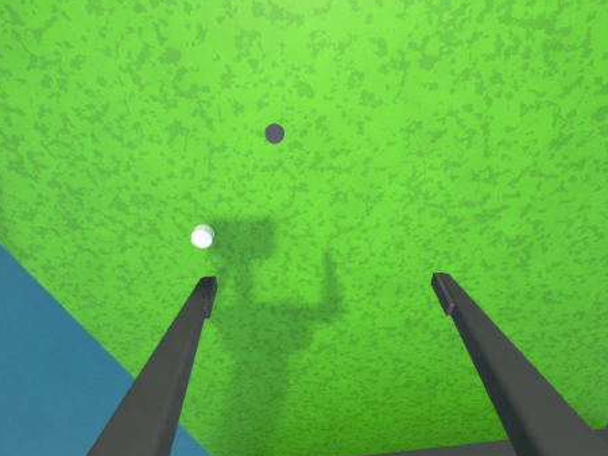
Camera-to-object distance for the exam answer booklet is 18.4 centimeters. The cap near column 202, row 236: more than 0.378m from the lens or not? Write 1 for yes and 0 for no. 1
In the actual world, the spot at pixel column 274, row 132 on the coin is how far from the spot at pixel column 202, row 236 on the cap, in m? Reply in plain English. It comes to 0.174m.
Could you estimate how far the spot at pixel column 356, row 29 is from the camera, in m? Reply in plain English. Approximately 0.326m.
